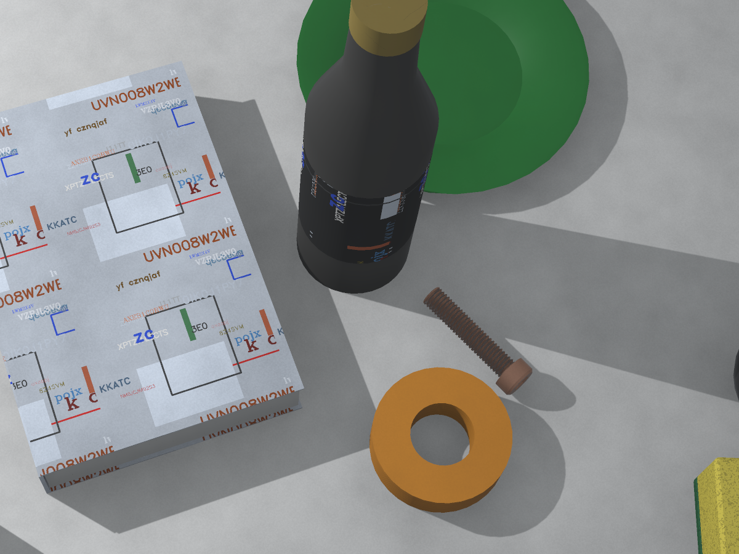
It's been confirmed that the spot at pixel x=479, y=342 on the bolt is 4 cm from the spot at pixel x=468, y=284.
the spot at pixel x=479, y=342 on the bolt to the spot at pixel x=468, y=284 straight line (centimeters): 4
